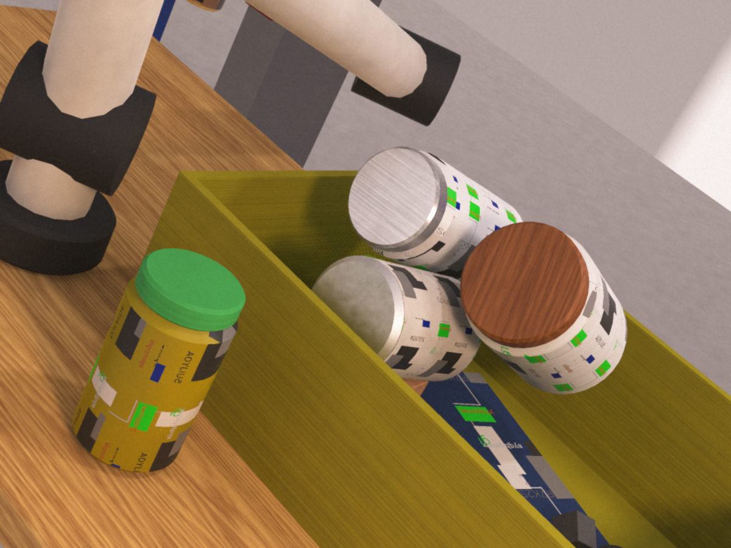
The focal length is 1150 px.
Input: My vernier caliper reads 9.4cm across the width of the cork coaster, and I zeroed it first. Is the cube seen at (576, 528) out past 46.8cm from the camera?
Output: Yes.
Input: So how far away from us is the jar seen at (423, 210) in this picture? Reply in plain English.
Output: Somewhere near 73.4cm.
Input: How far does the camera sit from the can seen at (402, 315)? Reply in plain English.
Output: Roughly 69.1cm.
